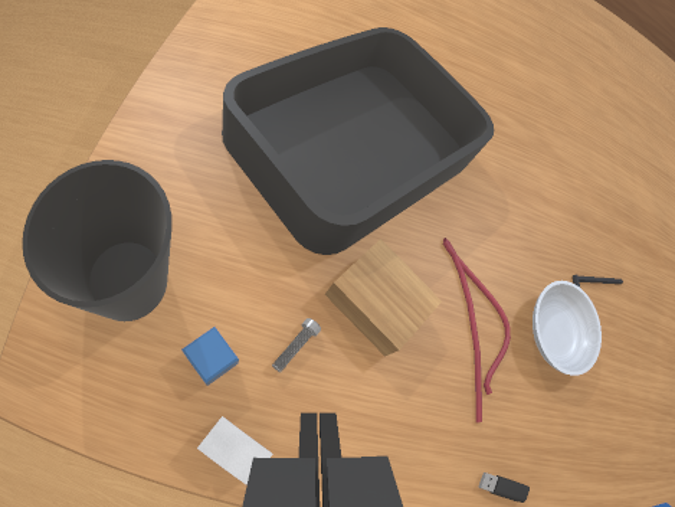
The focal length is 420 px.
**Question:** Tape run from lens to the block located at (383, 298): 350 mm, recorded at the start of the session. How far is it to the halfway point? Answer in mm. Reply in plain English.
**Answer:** That would be 175 mm.

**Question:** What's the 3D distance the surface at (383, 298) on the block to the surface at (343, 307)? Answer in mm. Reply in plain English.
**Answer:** It comes to 37 mm.

